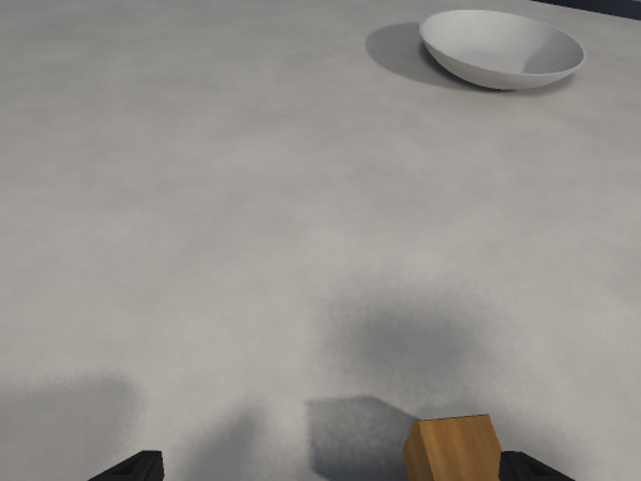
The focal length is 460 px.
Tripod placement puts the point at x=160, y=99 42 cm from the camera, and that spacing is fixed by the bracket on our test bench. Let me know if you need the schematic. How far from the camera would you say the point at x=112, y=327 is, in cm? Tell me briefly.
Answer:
24.8 cm.
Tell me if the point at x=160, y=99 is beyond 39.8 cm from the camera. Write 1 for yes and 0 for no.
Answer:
1
